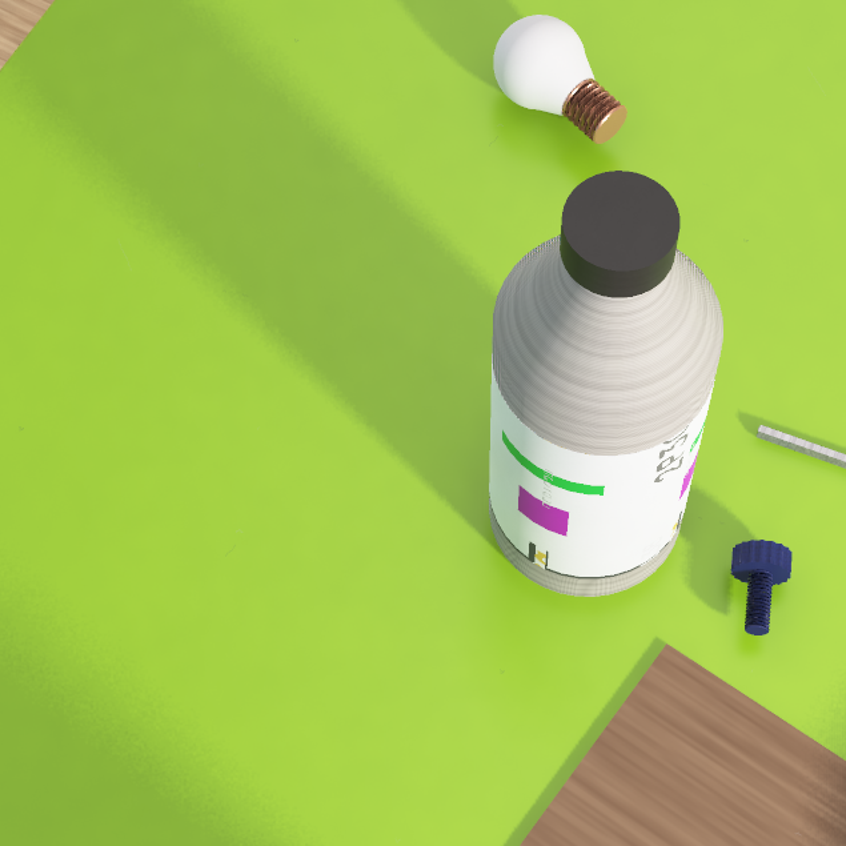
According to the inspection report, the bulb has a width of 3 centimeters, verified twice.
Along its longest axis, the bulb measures 5 centimeters.
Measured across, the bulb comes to 3 centimeters.
